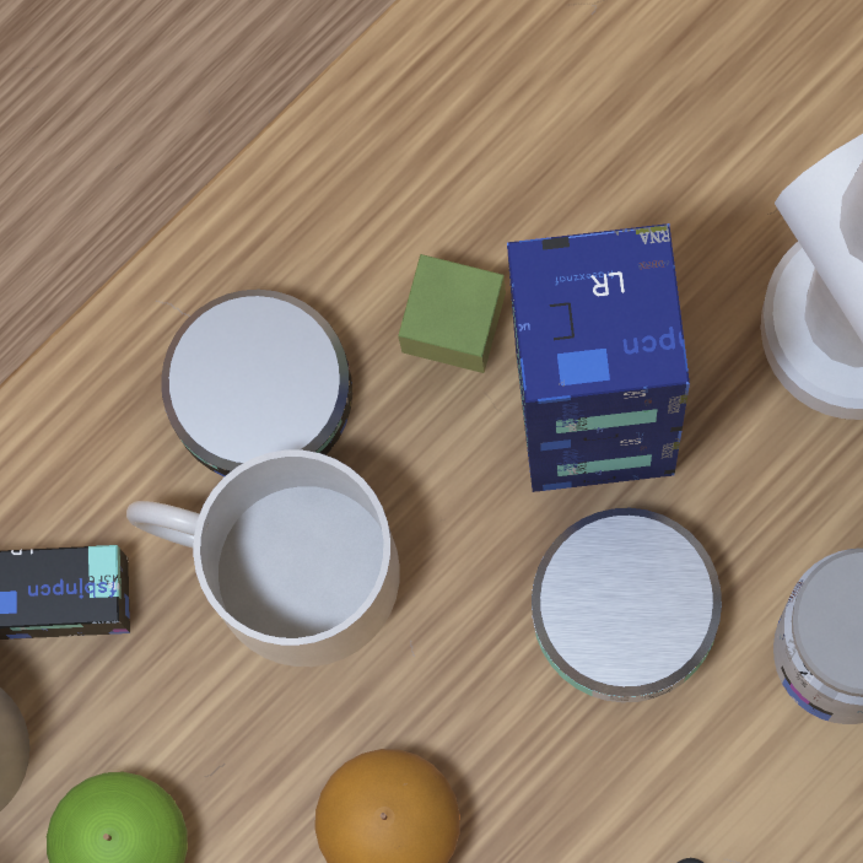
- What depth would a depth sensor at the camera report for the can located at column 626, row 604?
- 1.61 m
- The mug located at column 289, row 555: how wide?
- 0.1 m
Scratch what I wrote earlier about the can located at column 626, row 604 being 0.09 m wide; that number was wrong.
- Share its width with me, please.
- 0.08 m
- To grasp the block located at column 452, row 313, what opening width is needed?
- 0.04 m
